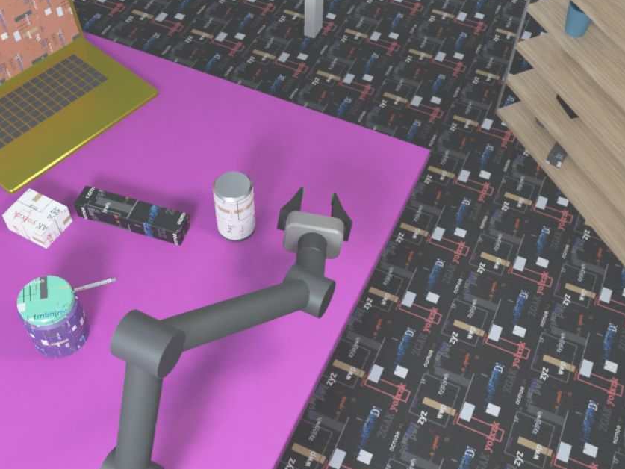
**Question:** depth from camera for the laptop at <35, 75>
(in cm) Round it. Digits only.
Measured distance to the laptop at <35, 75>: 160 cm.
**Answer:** 160

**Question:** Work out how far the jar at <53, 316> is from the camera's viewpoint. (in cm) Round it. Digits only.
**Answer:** 115

